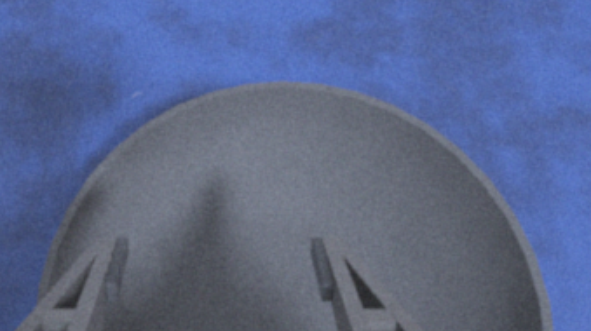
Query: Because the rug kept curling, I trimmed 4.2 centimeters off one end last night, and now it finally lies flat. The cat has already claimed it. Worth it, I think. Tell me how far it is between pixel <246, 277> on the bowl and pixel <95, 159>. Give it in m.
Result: 0.088 m.
